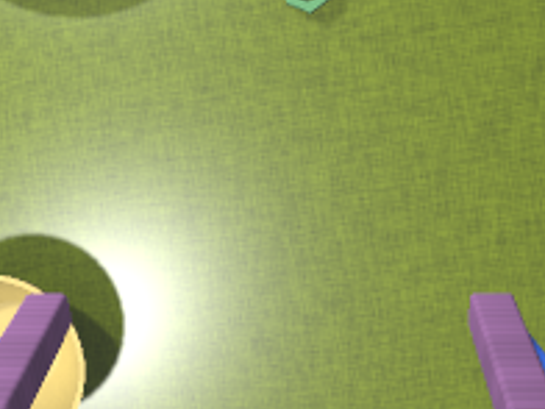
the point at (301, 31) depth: 14.4 inches
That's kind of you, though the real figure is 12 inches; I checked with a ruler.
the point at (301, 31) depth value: 12 inches
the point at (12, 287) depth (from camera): 12.9 inches
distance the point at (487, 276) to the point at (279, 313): 4 inches
